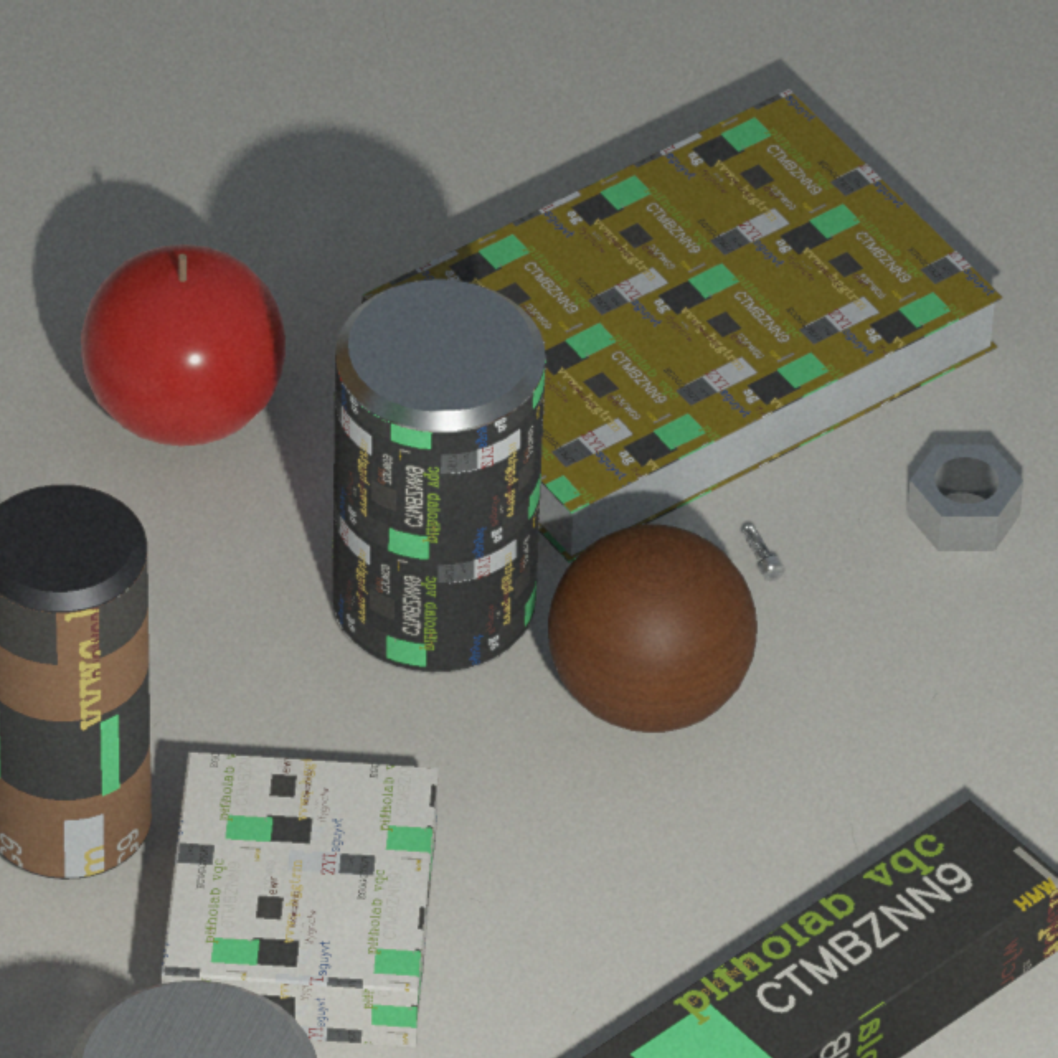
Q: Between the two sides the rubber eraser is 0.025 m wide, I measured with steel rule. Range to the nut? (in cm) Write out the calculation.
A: Real span ≈ 3.6 cm
Opposite edges: (908, 497), (1020, 497)
Apparent span = 1020 - 908 = 112 px
Focal length ≈ 8120 px
Distance = focal length × real span / apparent span = 8120 × 3.6 / 112 = 261.0 cm
